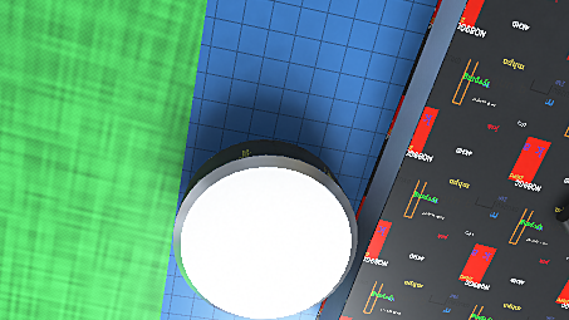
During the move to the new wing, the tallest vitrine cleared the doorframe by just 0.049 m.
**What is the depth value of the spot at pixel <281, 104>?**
0.209 m

